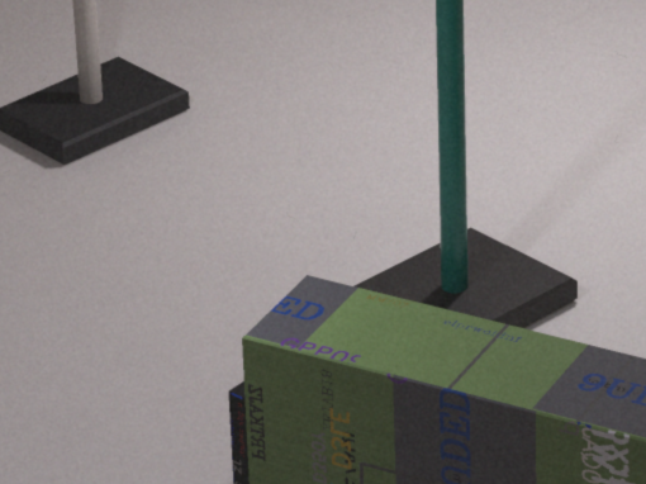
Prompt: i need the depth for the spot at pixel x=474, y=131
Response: 2.23 meters

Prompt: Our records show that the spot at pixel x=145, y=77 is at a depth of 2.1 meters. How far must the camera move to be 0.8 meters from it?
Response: 1.3 meters

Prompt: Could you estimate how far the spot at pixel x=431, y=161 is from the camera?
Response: 2.03 meters

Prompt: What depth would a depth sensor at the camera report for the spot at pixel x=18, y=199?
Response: 2.01 meters

